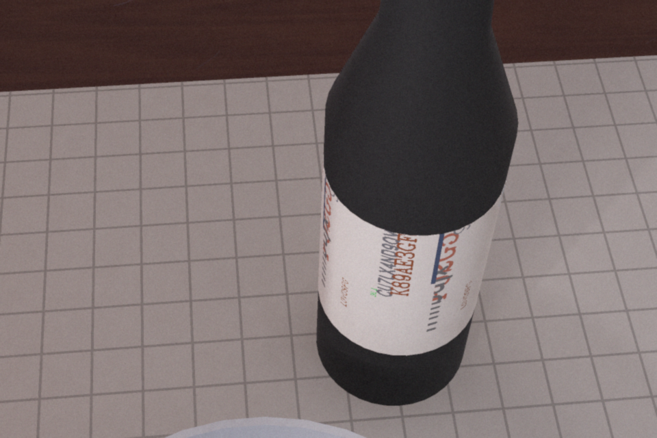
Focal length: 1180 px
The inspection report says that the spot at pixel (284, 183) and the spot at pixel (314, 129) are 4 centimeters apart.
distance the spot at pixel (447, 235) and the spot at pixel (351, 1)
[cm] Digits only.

60.3

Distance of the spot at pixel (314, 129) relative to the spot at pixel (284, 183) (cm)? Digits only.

4

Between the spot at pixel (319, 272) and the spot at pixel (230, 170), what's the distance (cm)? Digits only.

13.1

